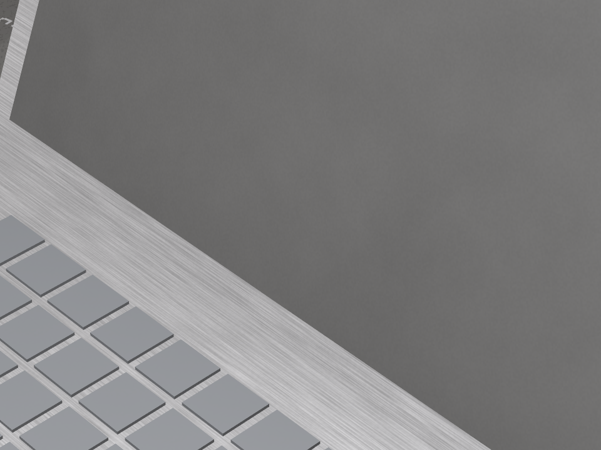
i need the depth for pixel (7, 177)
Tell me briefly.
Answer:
Roughly 578 mm from the viewpoint.
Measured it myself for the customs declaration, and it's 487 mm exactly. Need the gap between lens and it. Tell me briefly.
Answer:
Using the given value, 487 mm.
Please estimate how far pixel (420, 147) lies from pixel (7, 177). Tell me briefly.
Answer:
I get 129 mm.
